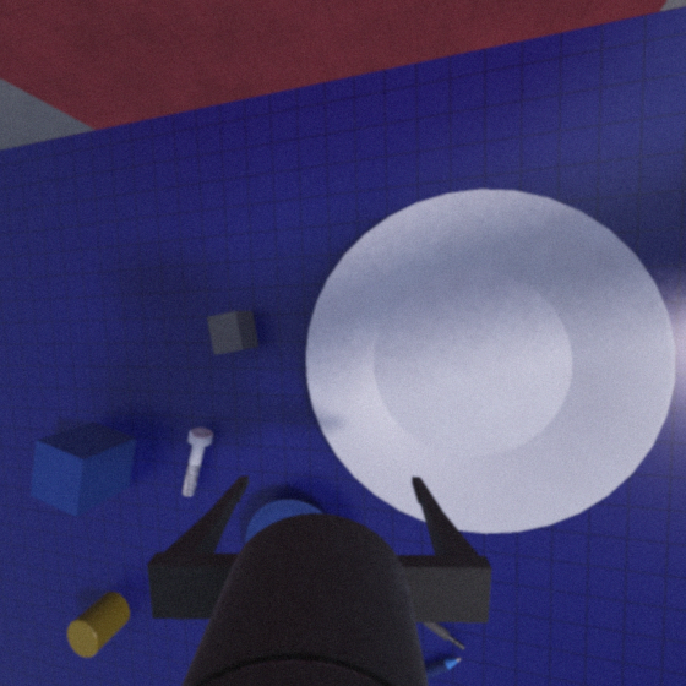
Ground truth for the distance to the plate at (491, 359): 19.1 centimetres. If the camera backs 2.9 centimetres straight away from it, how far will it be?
22 centimetres
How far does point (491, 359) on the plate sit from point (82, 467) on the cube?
26 centimetres
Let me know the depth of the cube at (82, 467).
22.4 centimetres
